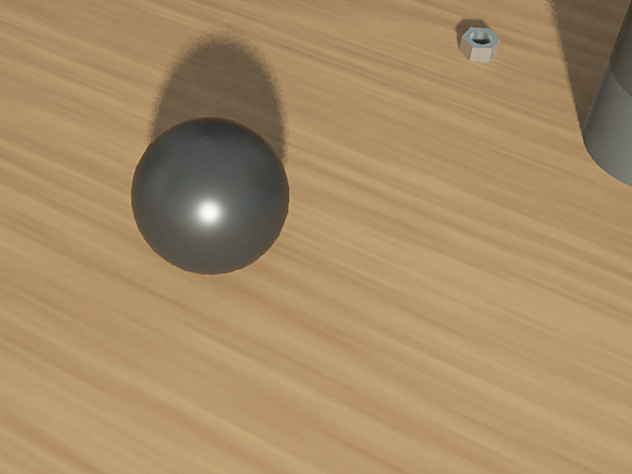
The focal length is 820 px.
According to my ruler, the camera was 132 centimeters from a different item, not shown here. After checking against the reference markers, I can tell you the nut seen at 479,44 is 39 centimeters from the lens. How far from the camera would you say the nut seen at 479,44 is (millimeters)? 390 mm
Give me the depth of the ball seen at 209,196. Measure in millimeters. approx. 267 mm
